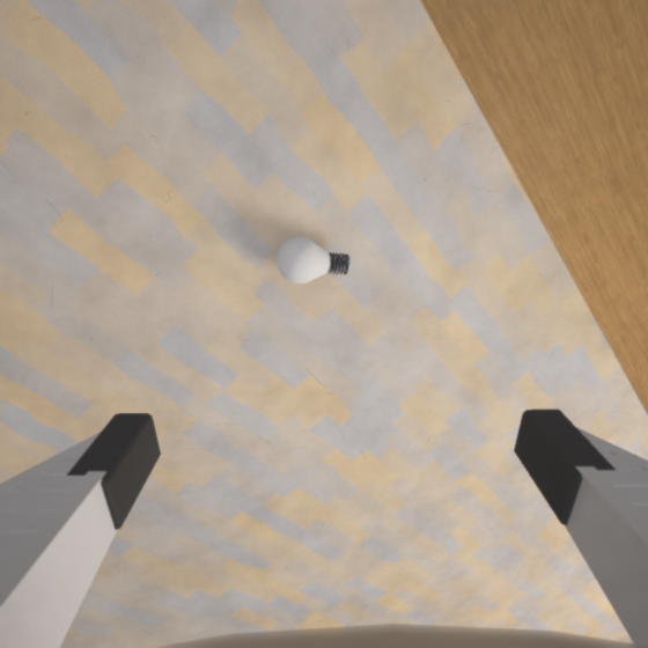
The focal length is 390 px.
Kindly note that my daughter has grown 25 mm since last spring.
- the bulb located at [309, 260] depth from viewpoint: 275 mm
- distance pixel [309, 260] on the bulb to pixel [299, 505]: 282 mm
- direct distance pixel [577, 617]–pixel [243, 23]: 942 mm
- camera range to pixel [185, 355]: 323 mm
